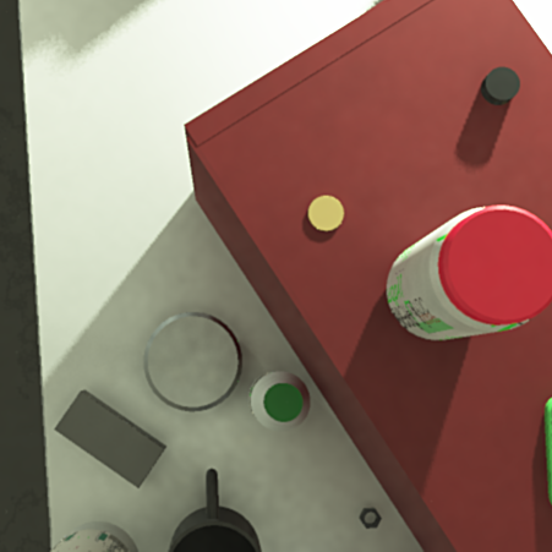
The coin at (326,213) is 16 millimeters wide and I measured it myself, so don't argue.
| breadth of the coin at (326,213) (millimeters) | 16 |
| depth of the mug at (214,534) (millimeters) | 544 |
